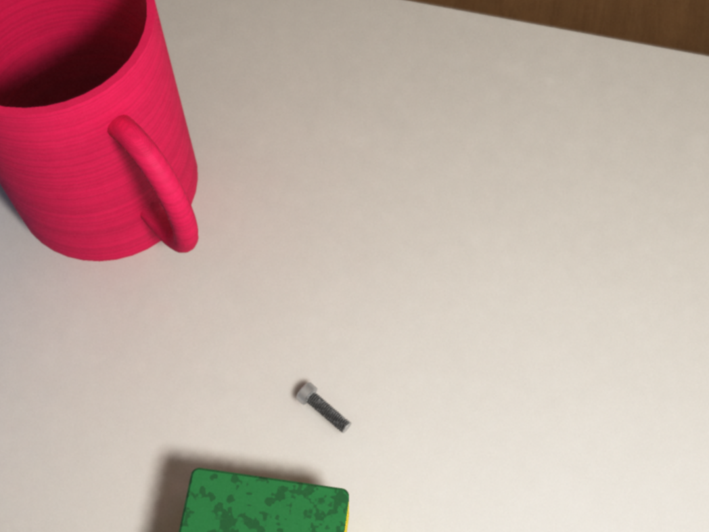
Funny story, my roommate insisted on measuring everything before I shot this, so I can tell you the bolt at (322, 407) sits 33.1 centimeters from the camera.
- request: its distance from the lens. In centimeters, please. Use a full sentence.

The distance between the lens and the bolt at (322, 407) is 33.1 centimeters.

